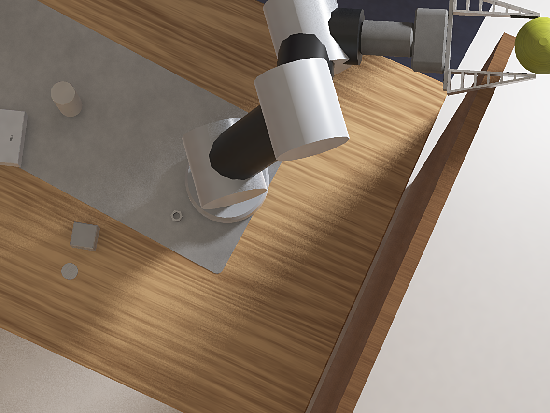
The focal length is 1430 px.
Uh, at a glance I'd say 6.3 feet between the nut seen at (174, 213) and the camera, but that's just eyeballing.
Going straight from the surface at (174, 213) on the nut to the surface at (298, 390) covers 1.1 feet.
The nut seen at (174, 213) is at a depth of 7.1 feet.
